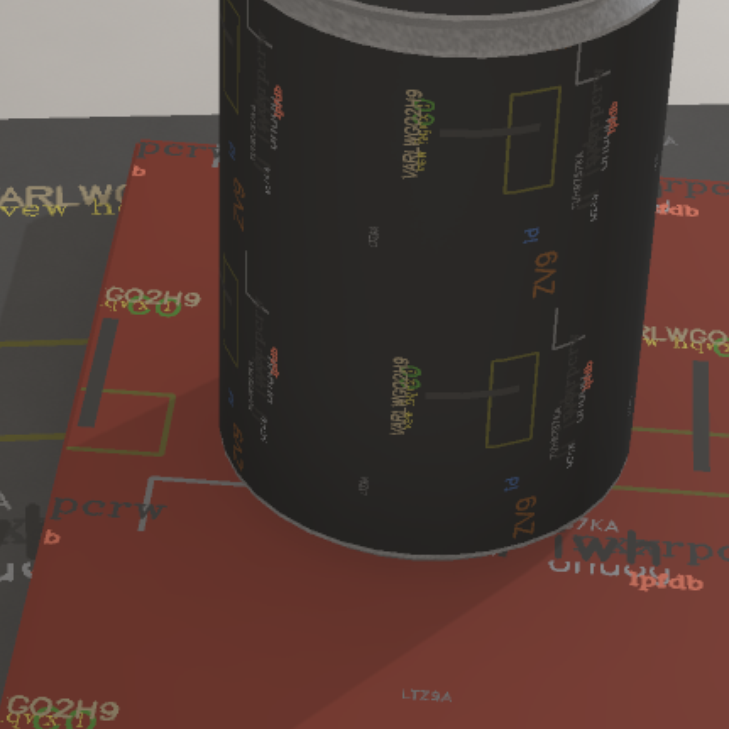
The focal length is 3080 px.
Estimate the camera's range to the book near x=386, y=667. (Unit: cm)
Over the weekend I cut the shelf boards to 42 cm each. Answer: 50.9 cm
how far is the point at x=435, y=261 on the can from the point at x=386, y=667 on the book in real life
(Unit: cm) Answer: 7.1 cm
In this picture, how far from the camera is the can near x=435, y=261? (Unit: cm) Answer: 48.5 cm
